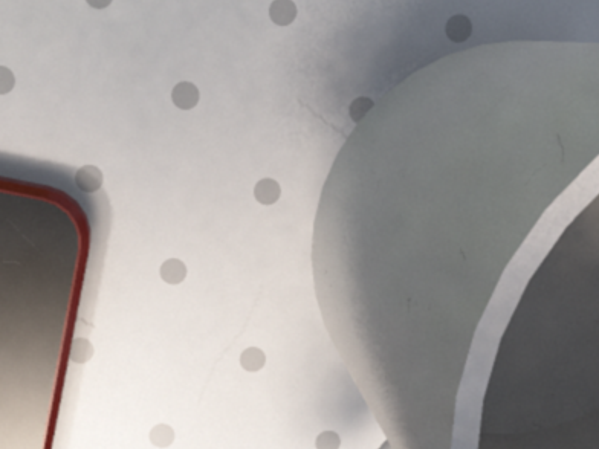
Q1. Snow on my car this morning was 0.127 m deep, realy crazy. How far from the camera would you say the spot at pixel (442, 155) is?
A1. approximately 0.156 m

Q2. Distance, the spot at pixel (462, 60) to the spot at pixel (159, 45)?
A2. approximately 0.057 m

